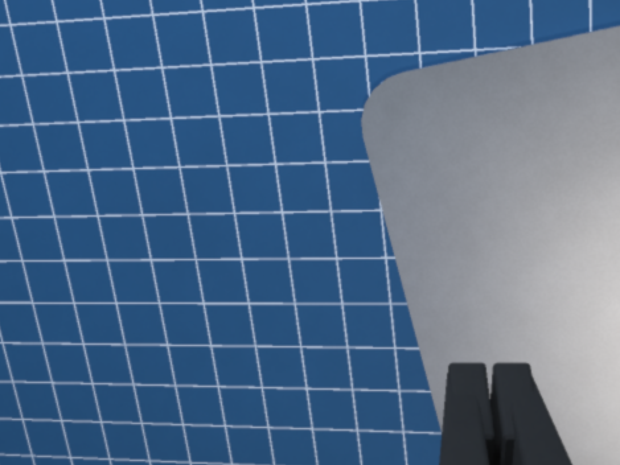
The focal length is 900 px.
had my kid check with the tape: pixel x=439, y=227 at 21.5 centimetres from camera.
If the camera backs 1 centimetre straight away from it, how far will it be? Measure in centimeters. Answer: 22.5 centimetres
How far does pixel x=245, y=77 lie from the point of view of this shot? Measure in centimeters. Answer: 21.6 centimetres
